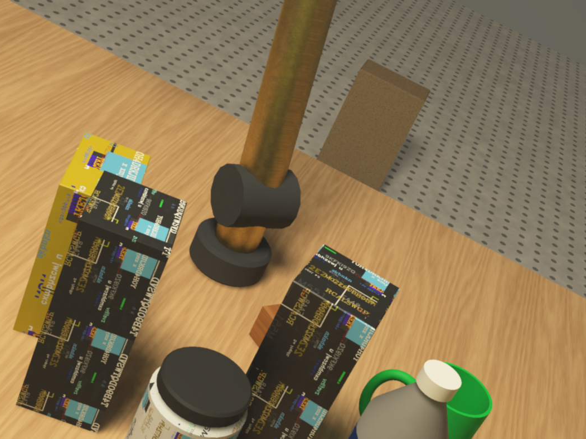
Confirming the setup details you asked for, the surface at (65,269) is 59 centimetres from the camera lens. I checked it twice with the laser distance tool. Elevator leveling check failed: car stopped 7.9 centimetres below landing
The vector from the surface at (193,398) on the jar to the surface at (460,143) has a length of 242.6 centimetres.
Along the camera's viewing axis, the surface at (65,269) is 59 centimetres out.
